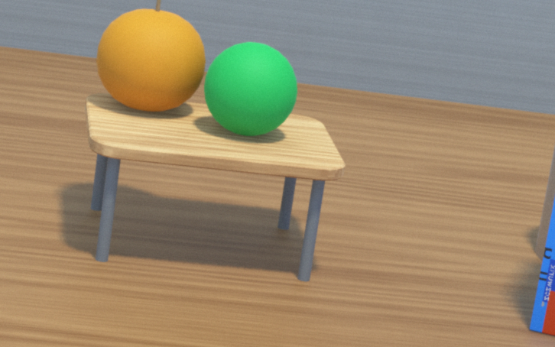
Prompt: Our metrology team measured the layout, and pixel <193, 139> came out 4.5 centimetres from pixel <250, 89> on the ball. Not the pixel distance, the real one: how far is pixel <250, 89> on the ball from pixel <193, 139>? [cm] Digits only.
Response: 4.5

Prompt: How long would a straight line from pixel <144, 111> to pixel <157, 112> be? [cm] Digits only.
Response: 0.8

